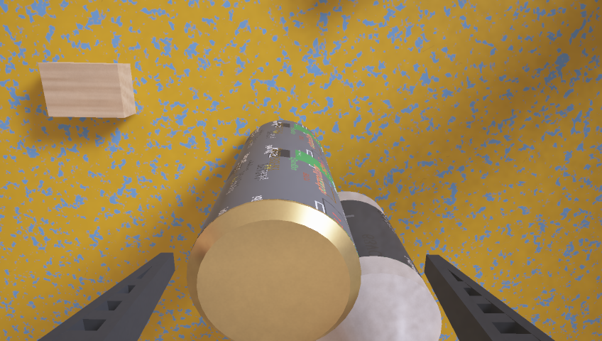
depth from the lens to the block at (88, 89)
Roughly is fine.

20 centimetres.

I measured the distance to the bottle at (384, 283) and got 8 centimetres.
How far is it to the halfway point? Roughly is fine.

4 centimetres.

